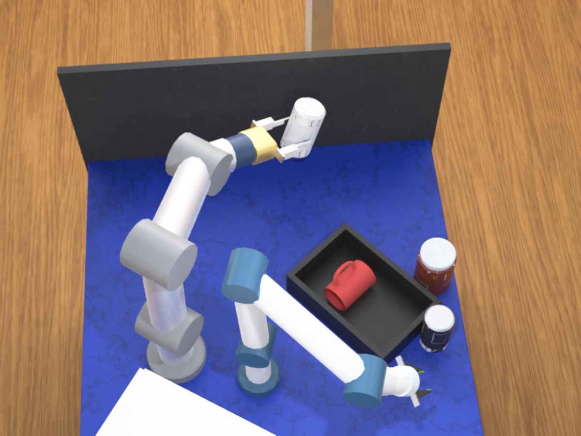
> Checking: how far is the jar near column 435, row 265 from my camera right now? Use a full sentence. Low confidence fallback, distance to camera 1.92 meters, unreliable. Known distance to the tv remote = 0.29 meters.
In camera coordinates, the jar near column 435, row 265 has a depth of 2.31 meters.
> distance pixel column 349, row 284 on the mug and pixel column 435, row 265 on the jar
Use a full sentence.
Measured in 3D, the distance from pixel column 349, row 284 on the mug to pixel column 435, row 265 on the jar is 0.2 meters.
